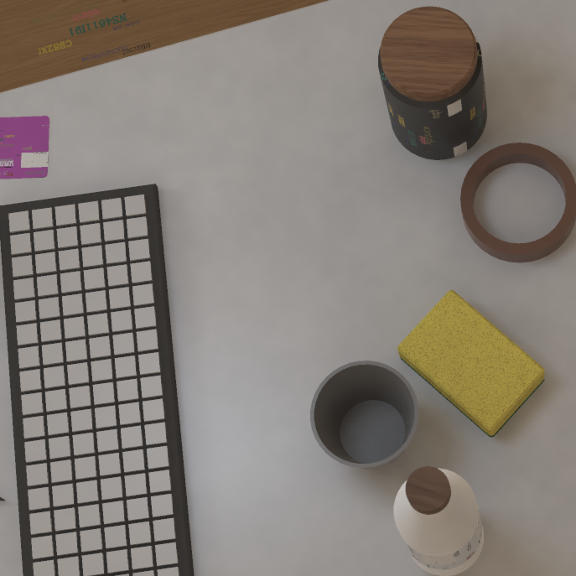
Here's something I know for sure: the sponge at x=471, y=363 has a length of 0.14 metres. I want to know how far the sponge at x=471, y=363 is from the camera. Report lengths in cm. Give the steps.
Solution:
Real size: about 14.0 cm (from the question)
Endpoints: (422, 319), (521, 406)
Size in pixels = sqrt((521 - 422)^2 + (406 - 319)^2) = 132 px
Focal length: about 2040 px
Depth = focal length * real size / size in pixels = 2040 * 14.0 / 132 = 216.4 cm
